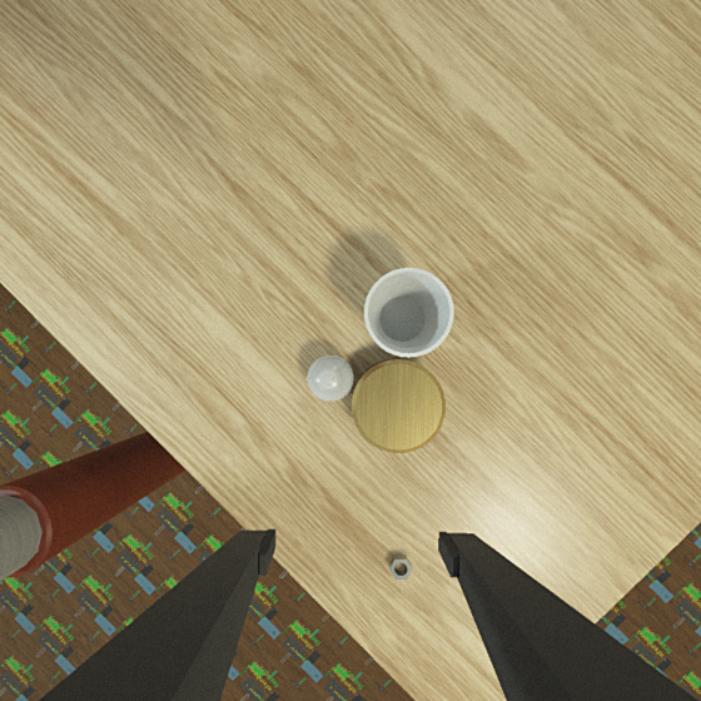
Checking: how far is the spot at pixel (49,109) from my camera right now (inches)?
~17.5 inches.
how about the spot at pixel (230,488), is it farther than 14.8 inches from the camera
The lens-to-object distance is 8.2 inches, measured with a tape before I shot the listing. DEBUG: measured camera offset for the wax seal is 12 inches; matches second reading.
Nope.
